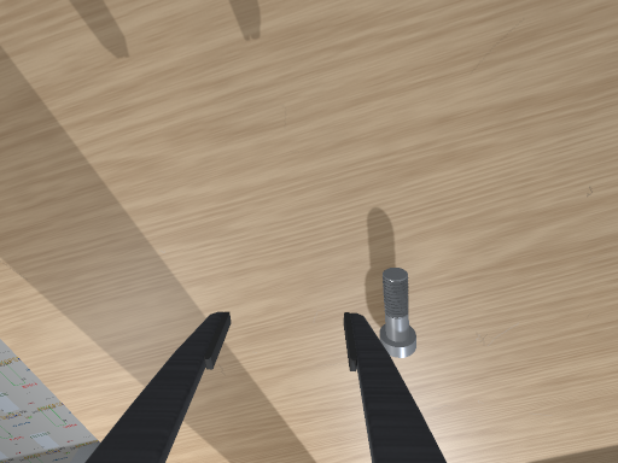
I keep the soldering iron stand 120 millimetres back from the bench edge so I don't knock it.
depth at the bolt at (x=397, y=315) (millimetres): 138
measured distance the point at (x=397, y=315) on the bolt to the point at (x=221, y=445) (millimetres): 161
